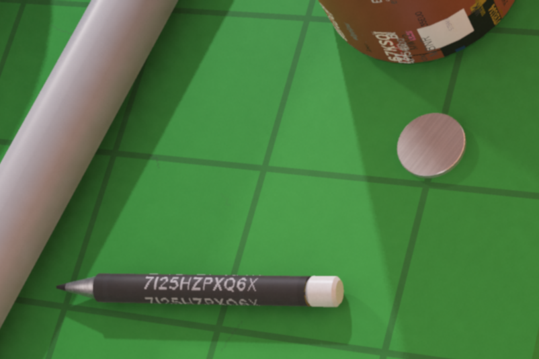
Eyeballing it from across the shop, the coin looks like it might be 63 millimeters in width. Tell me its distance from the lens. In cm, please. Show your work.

Real size ≈ 2.1 cm
Edges: (400, 161), (462, 130)
Size in the image = √((462 - 400)² + (161 - 130)²) = 69 px
Focal length ≈ 1690 px
Depth = focal length · real size / size in the image = 1690 · 2.1 / 69 = 51.4 cm
